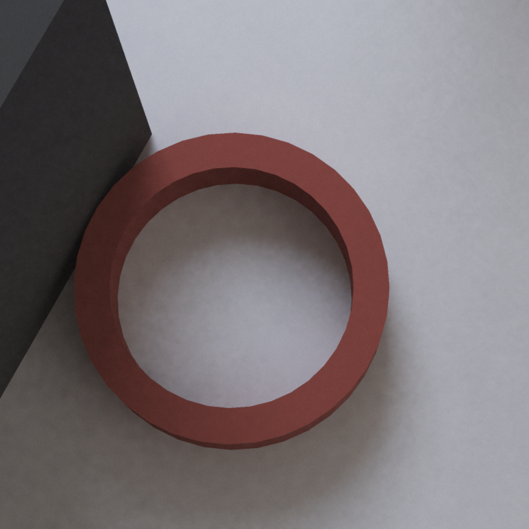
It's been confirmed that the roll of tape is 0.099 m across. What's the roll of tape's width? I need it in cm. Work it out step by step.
Actual size = 9.9 cm (as stated)
There's nothing to calculate: the width is 9.9 cm.
